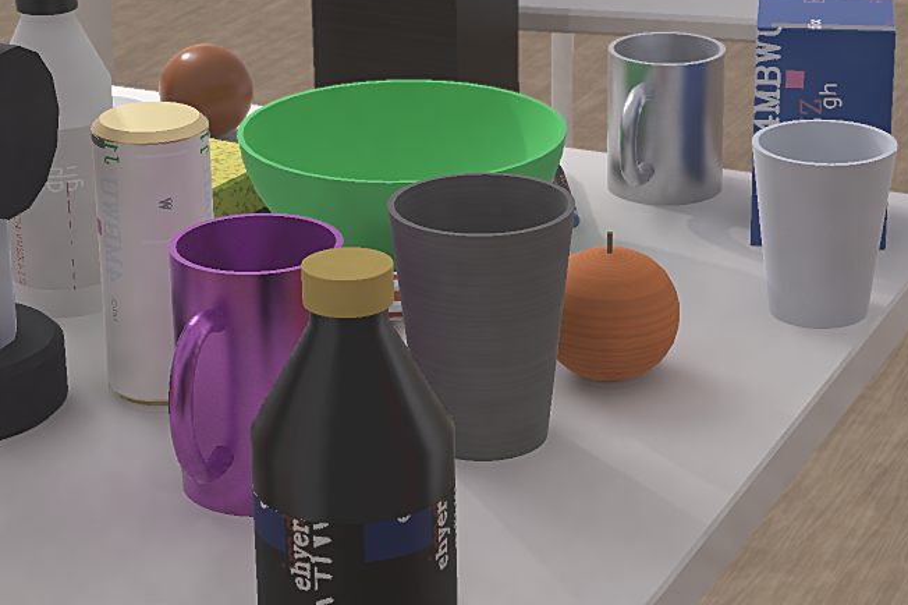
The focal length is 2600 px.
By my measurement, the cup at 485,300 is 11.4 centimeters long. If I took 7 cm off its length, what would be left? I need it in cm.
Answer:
4.4
